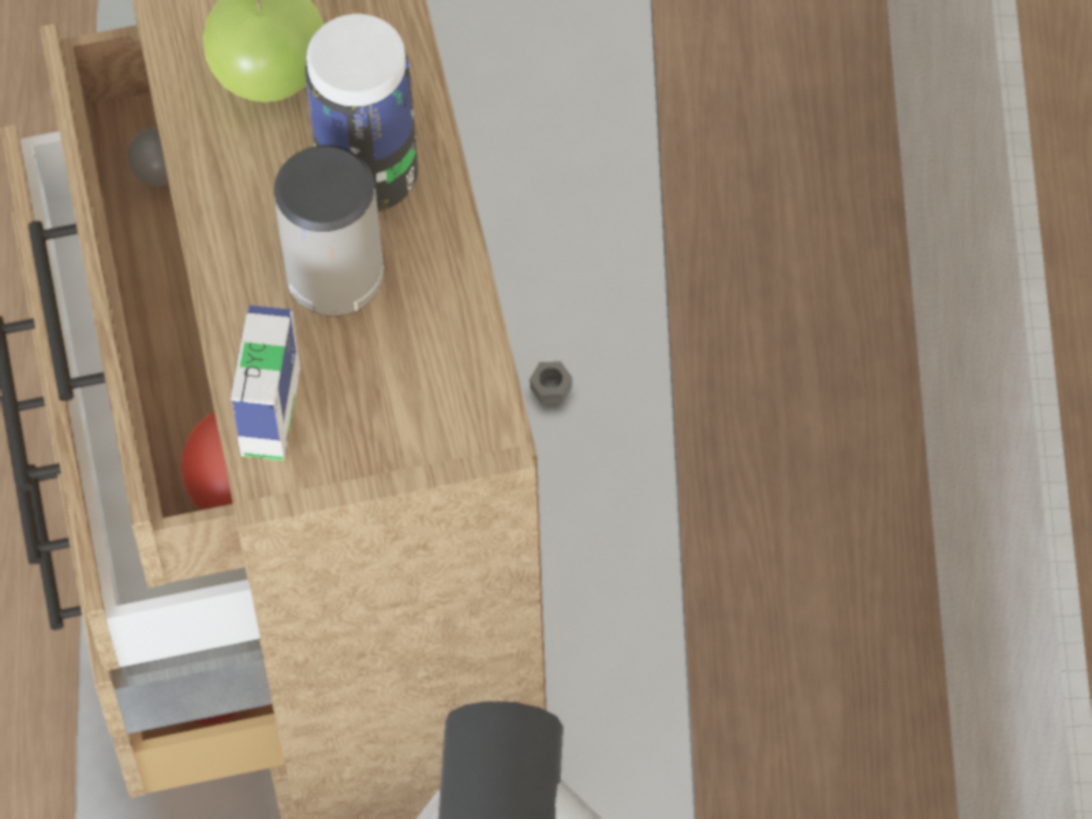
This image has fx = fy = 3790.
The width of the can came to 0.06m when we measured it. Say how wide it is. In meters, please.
0.06m, going by the figure you gave.

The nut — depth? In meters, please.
The camera is 3.03m from the nut.

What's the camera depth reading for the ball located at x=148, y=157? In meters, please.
That's 2.56m.

